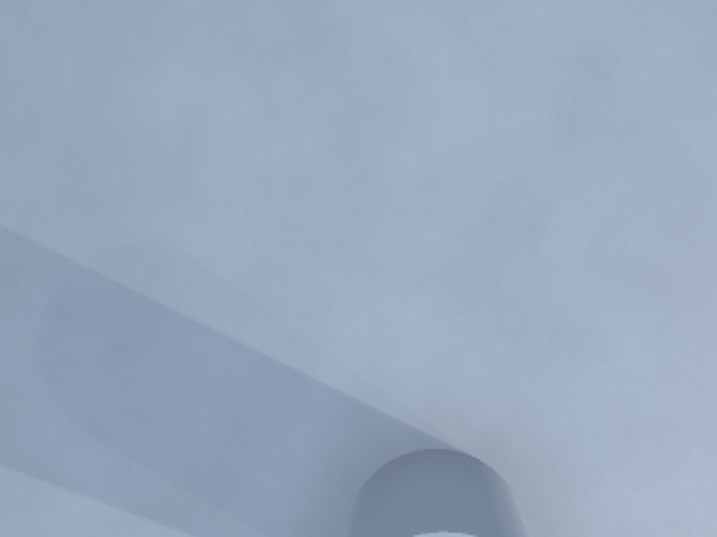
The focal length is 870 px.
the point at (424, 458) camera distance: 0.36 m
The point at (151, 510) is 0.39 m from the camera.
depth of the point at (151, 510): 0.39 m
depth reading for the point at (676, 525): 0.38 m
